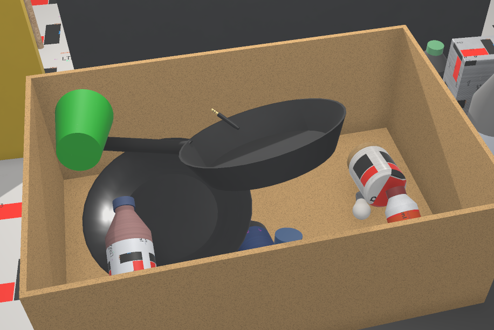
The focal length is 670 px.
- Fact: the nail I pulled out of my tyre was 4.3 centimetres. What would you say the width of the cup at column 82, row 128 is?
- 7.3 centimetres
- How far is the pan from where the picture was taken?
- 100.6 centimetres
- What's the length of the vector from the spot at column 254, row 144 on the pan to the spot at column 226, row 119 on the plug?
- 5.9 centimetres
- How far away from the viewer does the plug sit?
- 101.5 centimetres
